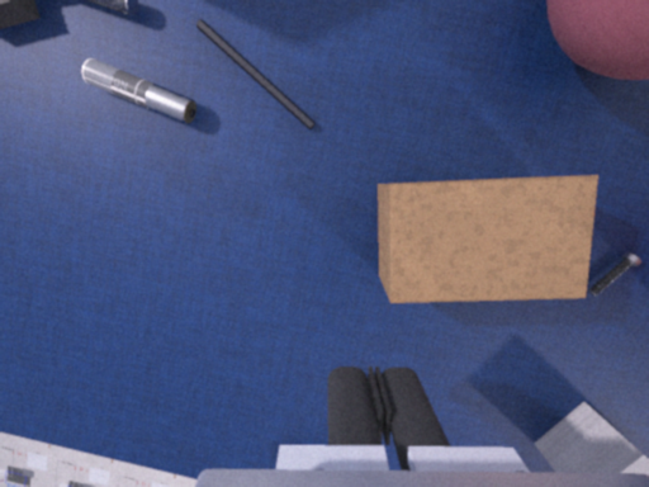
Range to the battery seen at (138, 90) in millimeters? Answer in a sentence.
The distance between the lens and the battery seen at (138, 90) is 132 millimetres.

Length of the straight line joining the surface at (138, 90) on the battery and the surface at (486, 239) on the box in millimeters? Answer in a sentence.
The straight-line distance between the surface at (138, 90) on the battery and the surface at (486, 239) on the box is 143 millimetres.

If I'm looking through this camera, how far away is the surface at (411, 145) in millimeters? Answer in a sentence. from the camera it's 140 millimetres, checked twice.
Measured from the camera, the surface at (411, 145) is 140 millimetres away.

